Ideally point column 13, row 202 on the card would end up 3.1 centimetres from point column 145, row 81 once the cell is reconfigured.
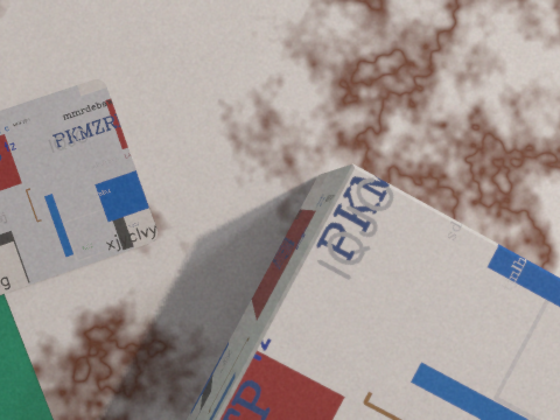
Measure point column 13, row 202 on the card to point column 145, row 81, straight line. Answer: ~5.6 centimetres
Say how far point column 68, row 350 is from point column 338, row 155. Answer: My estimate is 10.5 centimetres.
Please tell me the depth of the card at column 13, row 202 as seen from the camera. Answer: 20.6 centimetres or so.
